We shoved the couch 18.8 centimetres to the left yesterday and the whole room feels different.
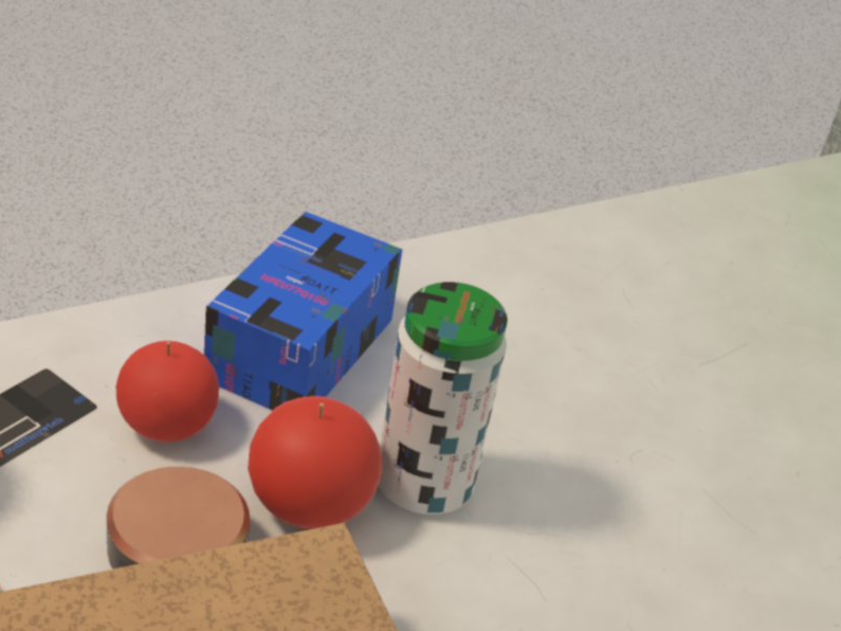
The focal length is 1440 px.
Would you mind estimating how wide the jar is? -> I'd put it at 6.1 centimetres.
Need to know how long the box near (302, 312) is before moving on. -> I'd say 15 centimetres.
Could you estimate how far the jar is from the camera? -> That's 83.7 centimetres.
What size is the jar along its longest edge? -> 14.9 centimetres end to end.
